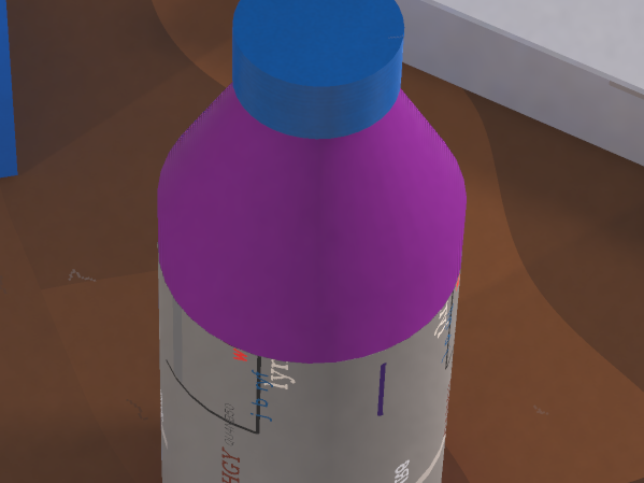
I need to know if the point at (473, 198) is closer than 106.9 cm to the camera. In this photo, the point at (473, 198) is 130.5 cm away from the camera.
Nope.
